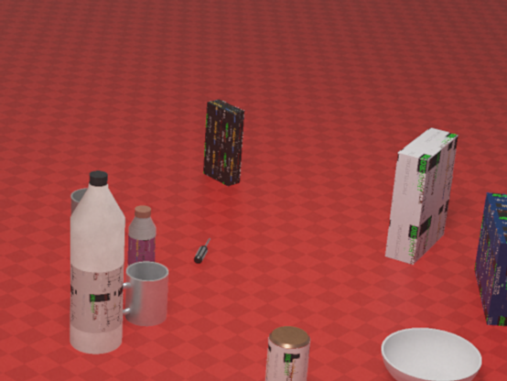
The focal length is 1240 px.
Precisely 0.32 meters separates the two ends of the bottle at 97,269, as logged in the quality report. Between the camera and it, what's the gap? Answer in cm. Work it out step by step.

Actual size: about 32.0 cm (given)
Opposite edges: (97, 170), (97, 353)
Size in pixels = 353 - 170 = 183 px
Distance from the camera = focal length * actual size / size in pixels = 1240 * 32.0 / 183 = 216.8 cm
